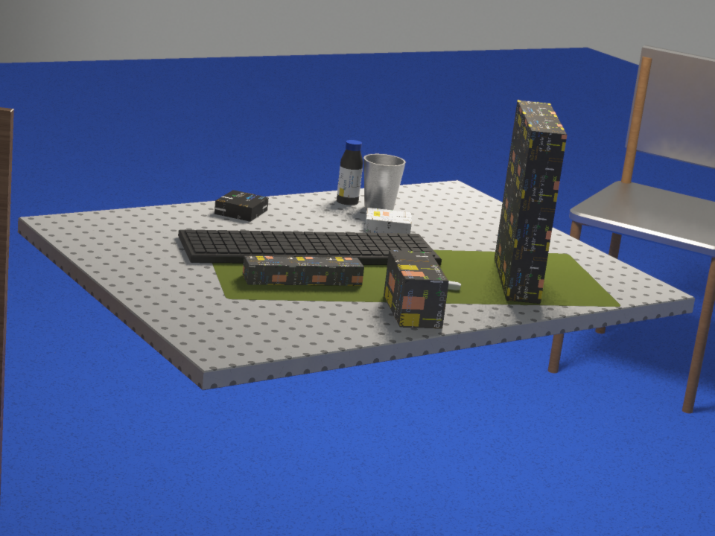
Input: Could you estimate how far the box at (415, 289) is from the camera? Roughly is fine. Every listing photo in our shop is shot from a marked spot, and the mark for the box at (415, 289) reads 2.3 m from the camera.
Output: 2.3 m
